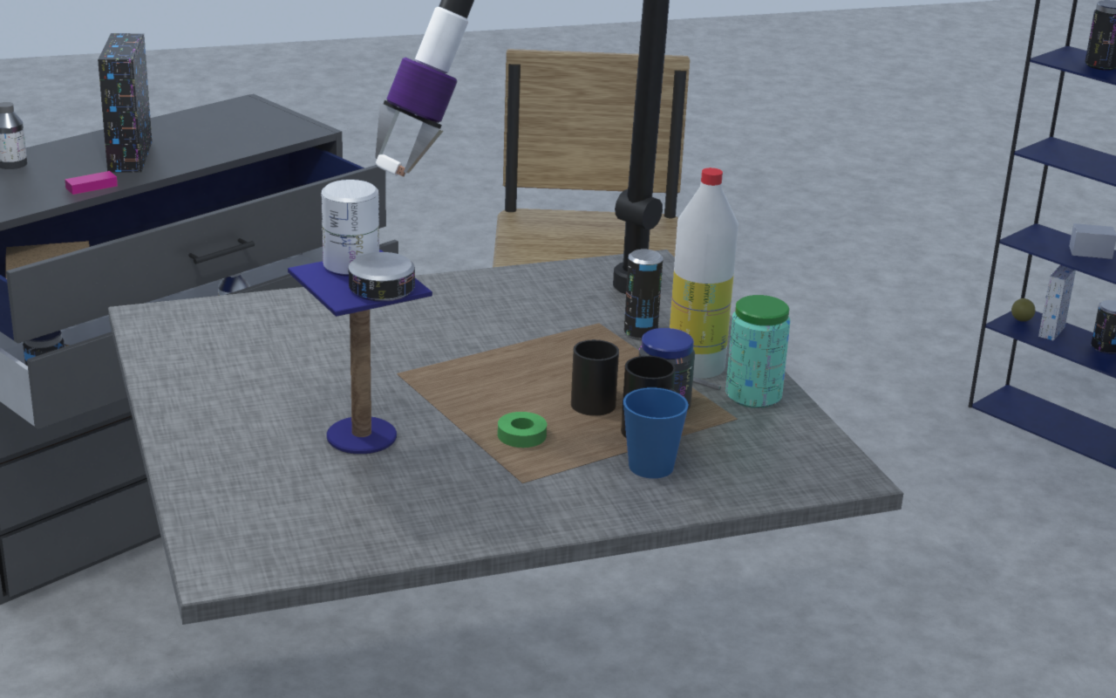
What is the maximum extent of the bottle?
I make the bottle about 0.32 metres.

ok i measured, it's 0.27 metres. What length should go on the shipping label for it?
0.27 metres, as you mentioned.

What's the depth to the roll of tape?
The camera is 1.98 metres from the roll of tape.

